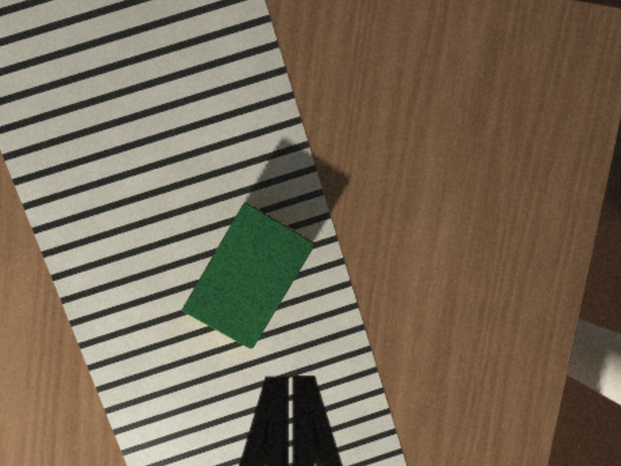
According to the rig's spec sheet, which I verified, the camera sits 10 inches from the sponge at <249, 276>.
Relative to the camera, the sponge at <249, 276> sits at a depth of 10 inches.
